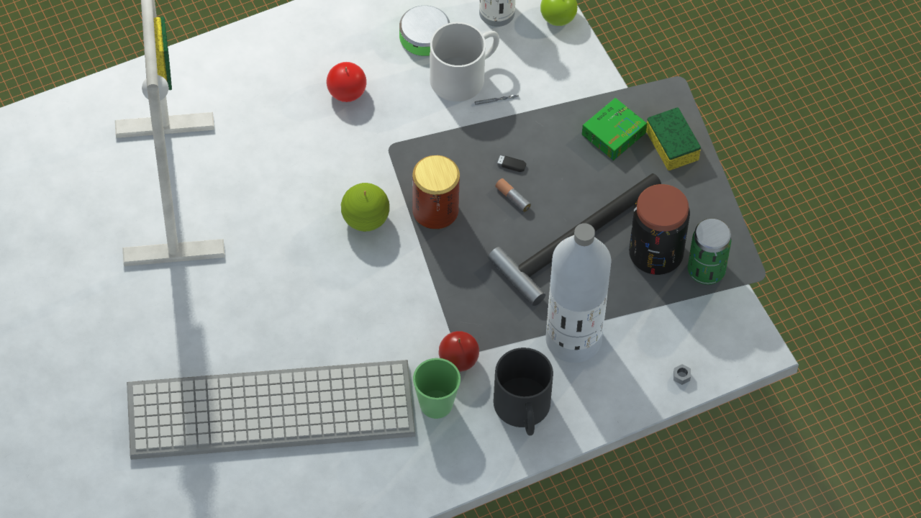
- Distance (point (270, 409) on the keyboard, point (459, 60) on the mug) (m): 0.7
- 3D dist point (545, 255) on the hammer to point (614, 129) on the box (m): 0.3
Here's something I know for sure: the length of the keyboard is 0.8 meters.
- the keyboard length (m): 0.8
